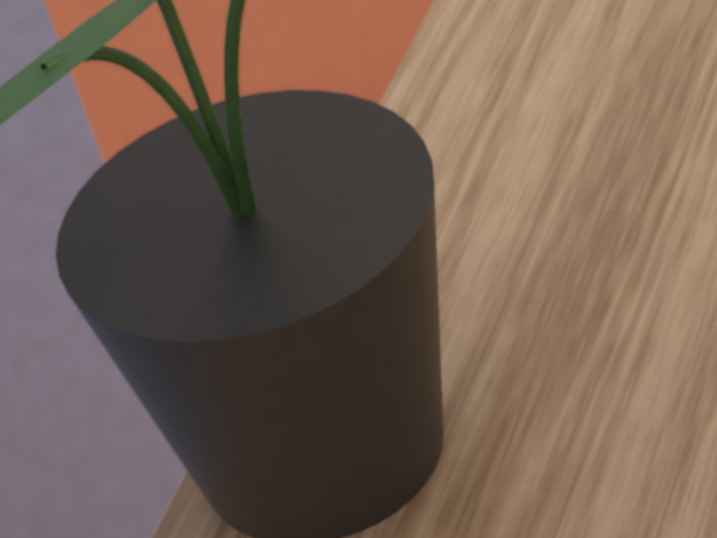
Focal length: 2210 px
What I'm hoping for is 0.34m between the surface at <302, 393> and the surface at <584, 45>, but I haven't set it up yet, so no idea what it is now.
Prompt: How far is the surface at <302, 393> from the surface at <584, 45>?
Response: Approximately 0.261m.

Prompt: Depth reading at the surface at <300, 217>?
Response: Approximately 0.608m.

